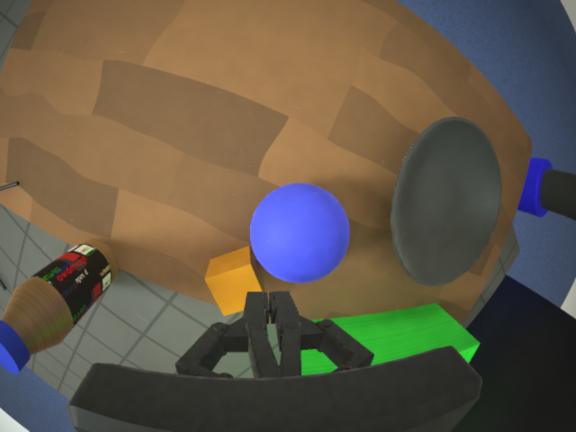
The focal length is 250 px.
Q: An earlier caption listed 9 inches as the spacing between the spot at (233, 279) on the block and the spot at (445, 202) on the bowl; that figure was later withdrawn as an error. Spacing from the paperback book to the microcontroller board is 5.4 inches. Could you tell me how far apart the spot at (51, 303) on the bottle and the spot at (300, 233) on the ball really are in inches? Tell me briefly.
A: Just about 6.1 inches.
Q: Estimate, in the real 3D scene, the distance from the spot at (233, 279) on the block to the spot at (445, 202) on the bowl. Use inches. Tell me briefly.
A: About 8.4 inches apart.
